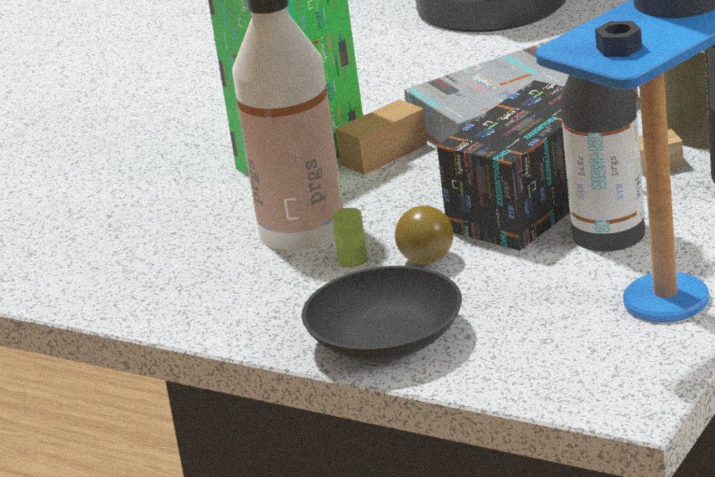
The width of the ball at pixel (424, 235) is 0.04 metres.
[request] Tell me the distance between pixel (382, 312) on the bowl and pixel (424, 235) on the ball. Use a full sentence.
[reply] Measured in 3D, the distance from pixel (382, 312) on the bowl to pixel (424, 235) on the ball is 0.07 metres.
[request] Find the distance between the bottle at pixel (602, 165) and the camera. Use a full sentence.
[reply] The range from the camera to the bottle at pixel (602, 165) is 1.44 metres.
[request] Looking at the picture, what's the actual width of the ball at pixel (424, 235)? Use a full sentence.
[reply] The physical width of the ball at pixel (424, 235) comes out to 0.04 metres.
